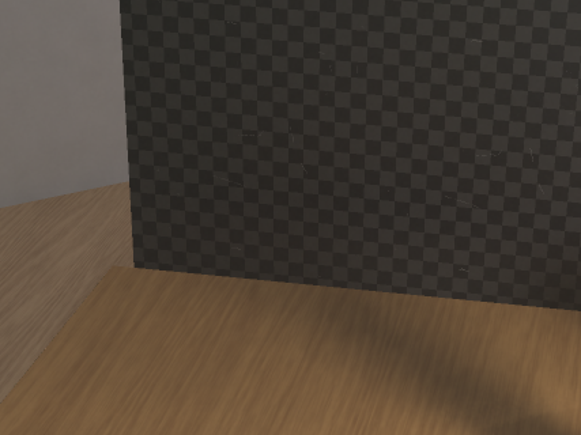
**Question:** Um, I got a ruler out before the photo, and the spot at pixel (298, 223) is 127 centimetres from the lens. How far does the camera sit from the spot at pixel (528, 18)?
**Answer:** 116 centimetres

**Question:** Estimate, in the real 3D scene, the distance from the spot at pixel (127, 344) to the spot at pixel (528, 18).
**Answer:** 40 centimetres

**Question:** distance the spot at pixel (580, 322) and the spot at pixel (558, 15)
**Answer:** 24 centimetres

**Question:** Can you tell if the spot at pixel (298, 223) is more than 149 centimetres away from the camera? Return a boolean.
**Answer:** false

